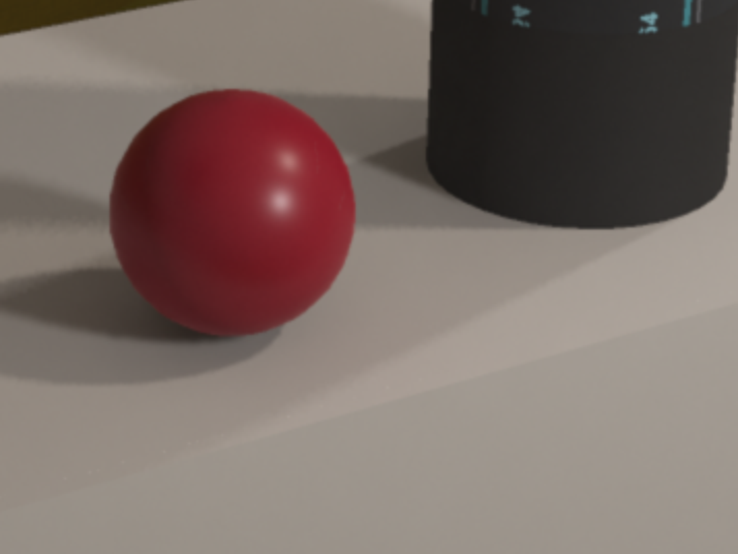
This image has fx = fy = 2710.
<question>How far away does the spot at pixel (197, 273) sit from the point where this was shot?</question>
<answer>45.1 centimeters</answer>
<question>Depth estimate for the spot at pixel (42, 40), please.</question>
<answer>59.4 centimeters</answer>
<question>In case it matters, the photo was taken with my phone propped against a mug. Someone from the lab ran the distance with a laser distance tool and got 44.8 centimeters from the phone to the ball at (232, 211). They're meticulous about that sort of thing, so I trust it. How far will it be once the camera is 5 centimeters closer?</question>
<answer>39.8 centimeters</answer>
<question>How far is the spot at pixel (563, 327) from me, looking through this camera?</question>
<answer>48 centimeters</answer>
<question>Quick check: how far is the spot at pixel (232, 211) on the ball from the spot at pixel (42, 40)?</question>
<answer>16 centimeters</answer>
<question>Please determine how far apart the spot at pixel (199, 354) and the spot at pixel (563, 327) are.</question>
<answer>6.5 centimeters</answer>
